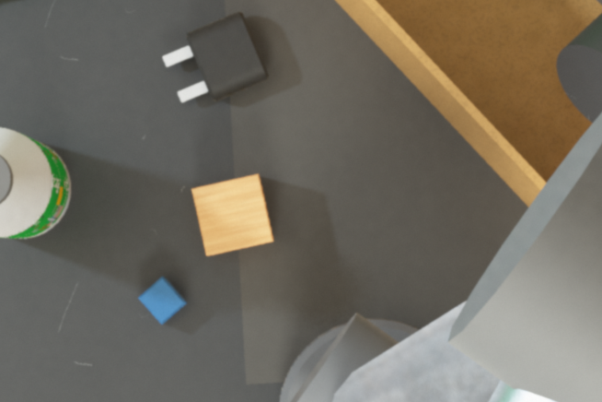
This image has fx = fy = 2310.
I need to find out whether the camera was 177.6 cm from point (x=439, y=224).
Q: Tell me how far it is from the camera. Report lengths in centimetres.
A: 133.1 cm
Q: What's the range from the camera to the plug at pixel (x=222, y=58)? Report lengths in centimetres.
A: 130.9 cm
